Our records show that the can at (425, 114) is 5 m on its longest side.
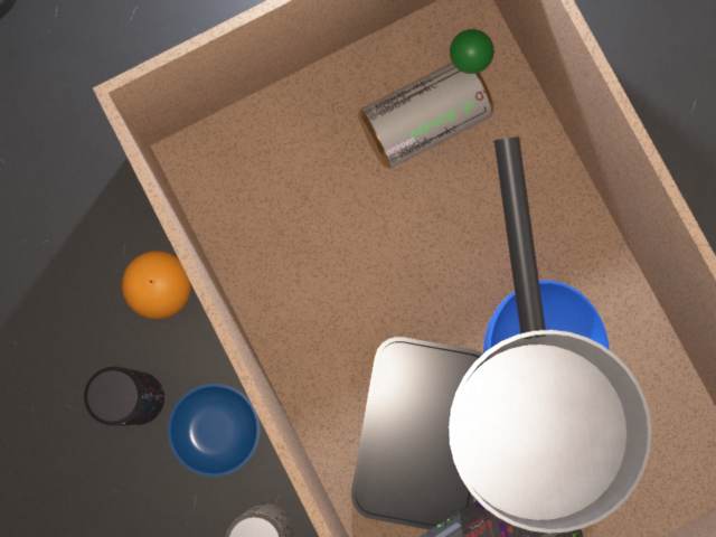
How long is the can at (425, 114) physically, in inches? I think there's been a mix-up: it looks like 5 inches, not 5 m.
